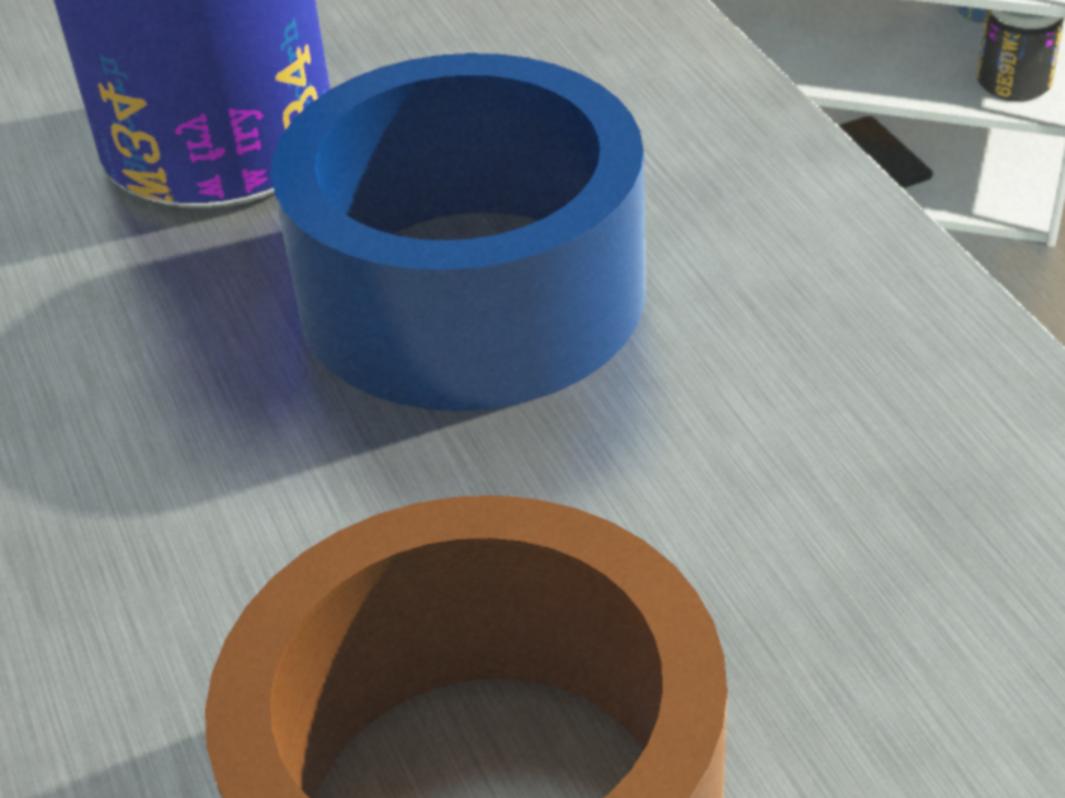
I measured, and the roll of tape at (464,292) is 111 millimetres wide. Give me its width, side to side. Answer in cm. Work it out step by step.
True size = 11.1 cm (from the question)
There's nothing to calculate: the width is 11.1 cm.
